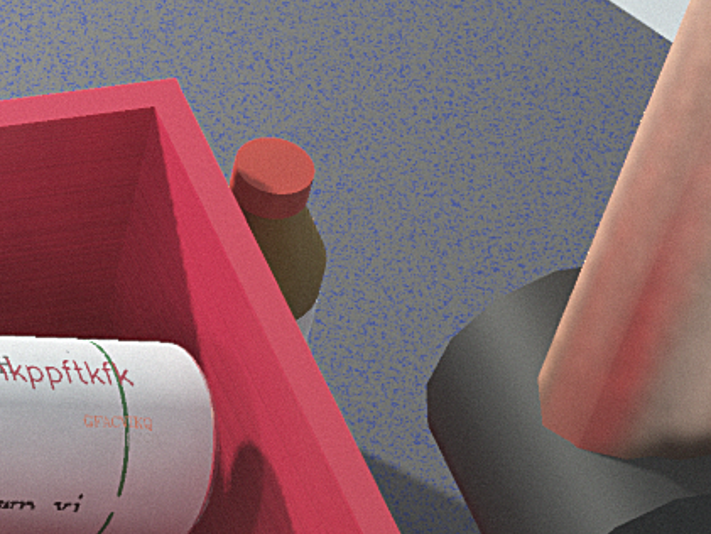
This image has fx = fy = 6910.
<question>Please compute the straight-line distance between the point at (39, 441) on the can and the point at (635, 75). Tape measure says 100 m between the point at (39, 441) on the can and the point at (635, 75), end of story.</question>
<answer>100 m can't be right. It looks like about 0.5 m.</answer>
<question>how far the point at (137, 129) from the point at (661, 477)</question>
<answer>0.25 m</answer>
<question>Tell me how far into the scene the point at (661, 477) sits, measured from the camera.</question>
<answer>2.43 m</answer>
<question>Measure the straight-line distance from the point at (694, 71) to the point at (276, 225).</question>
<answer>0.27 m</answer>
